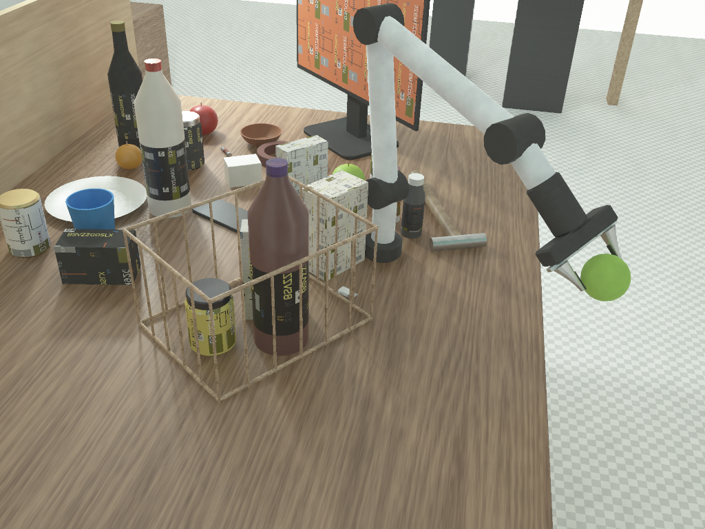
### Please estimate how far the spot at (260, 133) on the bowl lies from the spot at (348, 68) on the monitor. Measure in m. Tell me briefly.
Close to 0.277 meters.

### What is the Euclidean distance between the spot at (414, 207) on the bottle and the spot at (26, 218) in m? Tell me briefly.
About 0.715 meters, straight-line.

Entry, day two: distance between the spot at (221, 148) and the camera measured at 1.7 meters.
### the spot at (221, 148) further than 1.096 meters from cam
Yes

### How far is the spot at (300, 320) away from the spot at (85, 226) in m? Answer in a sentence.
I get 0.466 meters.

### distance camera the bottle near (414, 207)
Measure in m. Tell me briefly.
1.359 meters.

